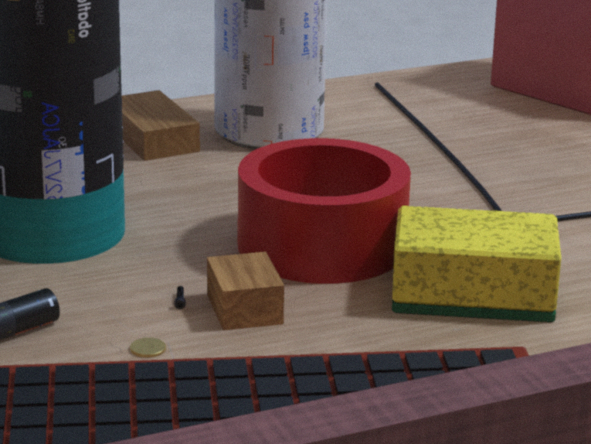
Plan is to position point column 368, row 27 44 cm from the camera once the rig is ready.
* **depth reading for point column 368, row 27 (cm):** 334
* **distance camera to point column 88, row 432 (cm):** 75
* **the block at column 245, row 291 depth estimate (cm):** 87
